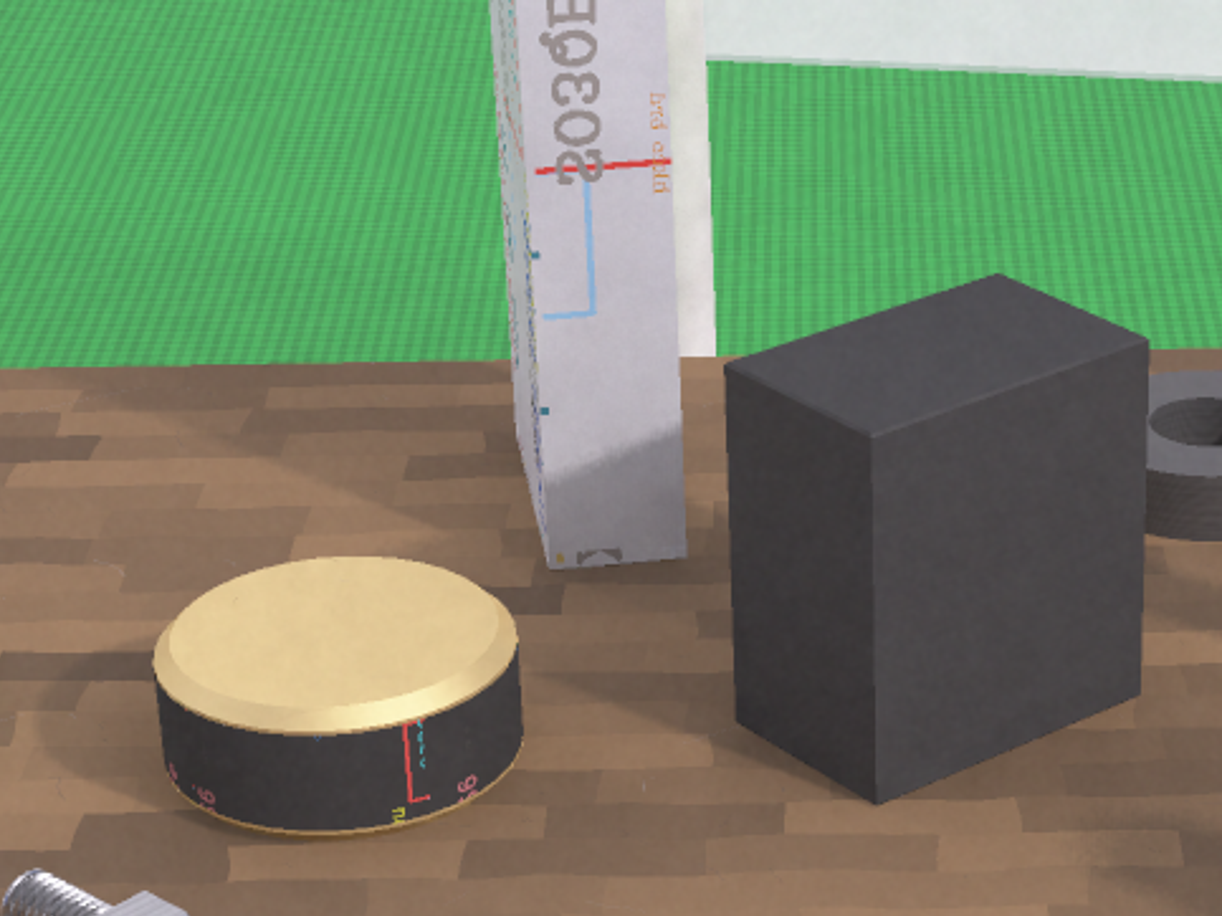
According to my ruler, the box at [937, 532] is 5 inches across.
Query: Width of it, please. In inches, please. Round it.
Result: 5 inches
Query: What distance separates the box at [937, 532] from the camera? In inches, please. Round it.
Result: 44 inches
